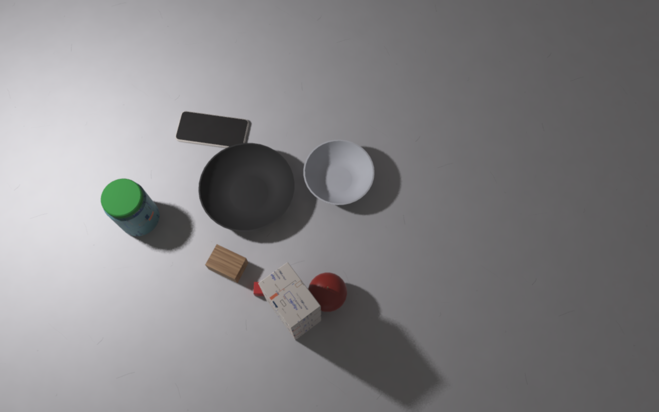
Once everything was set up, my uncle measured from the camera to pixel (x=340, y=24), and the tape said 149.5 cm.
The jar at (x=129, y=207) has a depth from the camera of 117.8 cm.
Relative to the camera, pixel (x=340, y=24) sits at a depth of 149.5 cm.
